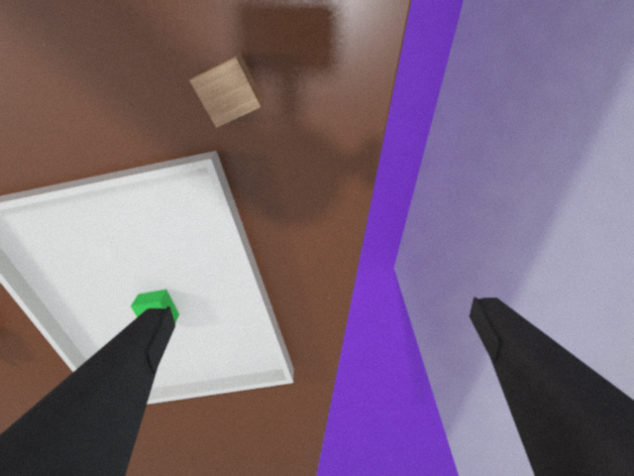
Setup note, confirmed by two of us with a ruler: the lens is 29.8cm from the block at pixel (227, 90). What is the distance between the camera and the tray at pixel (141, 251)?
~39.8cm

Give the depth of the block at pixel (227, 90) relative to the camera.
29.8cm

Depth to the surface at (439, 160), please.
~97.4cm

